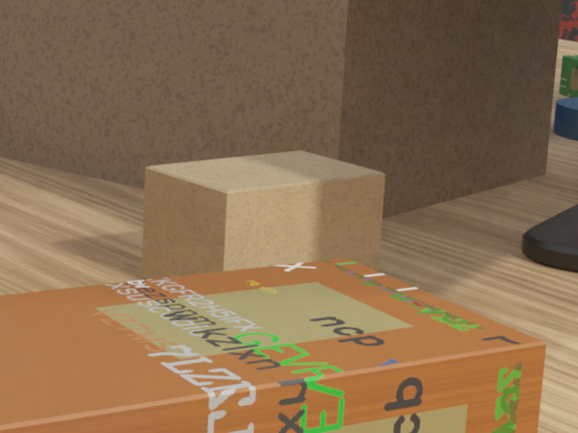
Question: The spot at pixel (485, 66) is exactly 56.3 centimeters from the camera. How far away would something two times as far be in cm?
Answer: 112.6 centimeters.

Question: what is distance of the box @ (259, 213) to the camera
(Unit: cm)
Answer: 41 centimeters.

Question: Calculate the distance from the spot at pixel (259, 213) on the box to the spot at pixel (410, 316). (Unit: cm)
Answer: 9.8 centimeters.

